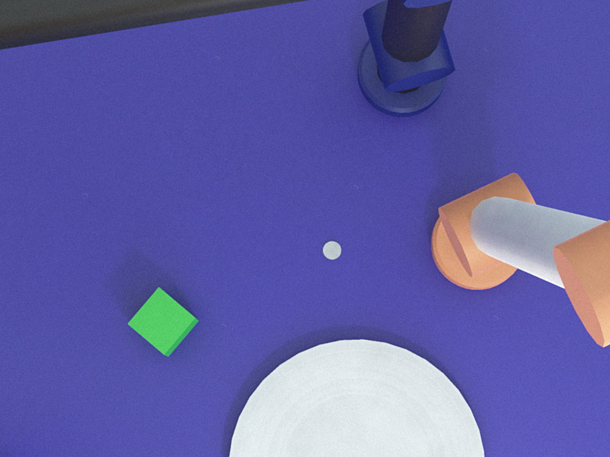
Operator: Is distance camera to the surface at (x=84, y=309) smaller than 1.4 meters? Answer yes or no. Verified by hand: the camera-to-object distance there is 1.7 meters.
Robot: no
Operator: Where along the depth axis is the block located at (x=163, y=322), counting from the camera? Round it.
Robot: 1.7 meters
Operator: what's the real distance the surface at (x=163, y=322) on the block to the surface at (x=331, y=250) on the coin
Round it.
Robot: 0.2 meters
